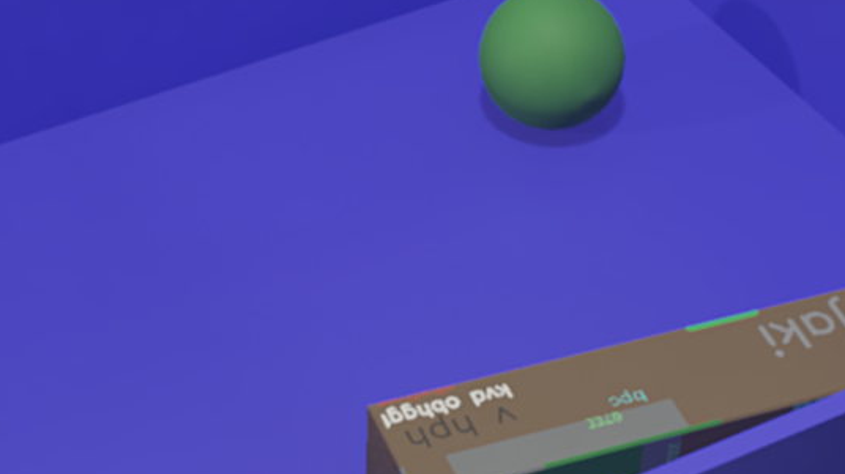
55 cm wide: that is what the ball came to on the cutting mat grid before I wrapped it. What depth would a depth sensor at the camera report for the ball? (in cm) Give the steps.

55 cm can't be right, so I'll go by the picture.
Real span ≈ 5.5 cm
Endpoints: (500, 108), (603, 5)
Apparent span = sqrt((603 - 500)^2 + (108 - 5)^2) = 146 px
Focal length ≈ 2430 px
Depth = focal length * real span / apparent span = 2430 * 5.5 / 146 = 91.5 cm
